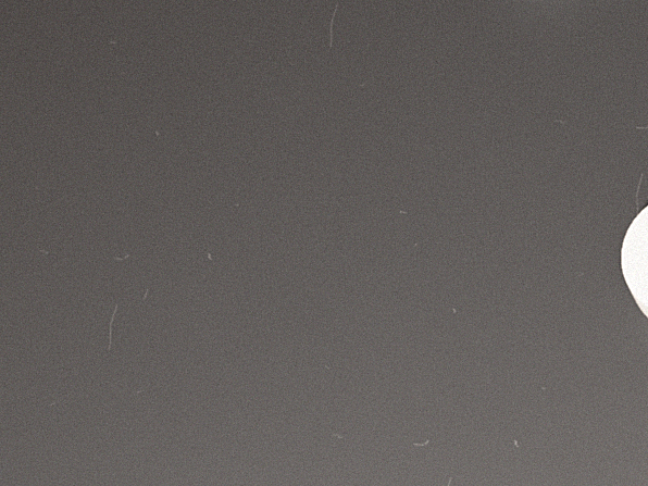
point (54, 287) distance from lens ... 4.7 feet
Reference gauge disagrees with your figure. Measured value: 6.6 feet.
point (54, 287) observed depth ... 6.6 feet
